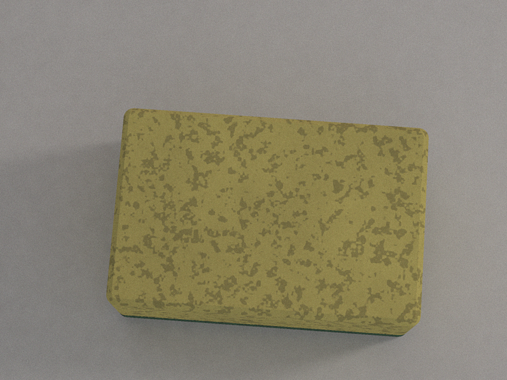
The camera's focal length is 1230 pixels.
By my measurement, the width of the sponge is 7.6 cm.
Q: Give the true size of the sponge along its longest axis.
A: 10.7 cm
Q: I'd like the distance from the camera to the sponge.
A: 42.5 cm
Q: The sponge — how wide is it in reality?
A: 7.6 cm
